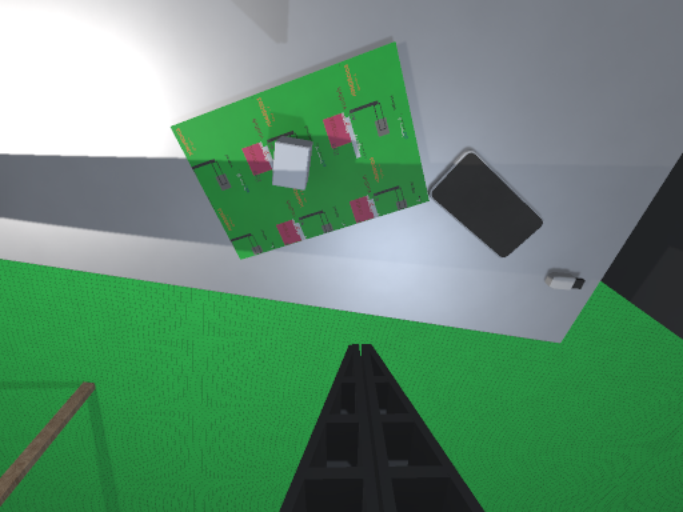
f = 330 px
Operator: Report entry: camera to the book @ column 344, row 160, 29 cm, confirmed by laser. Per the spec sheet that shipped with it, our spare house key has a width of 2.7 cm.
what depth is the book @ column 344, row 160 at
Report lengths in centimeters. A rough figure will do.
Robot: 29 cm
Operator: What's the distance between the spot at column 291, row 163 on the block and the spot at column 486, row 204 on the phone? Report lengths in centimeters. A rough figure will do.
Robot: 19 cm
